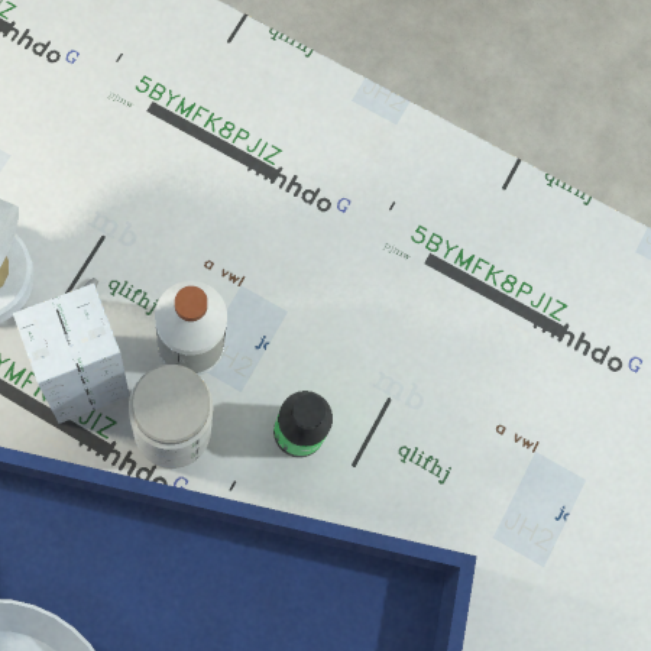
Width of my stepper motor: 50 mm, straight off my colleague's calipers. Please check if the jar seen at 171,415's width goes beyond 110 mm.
no
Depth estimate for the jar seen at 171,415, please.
1182 mm
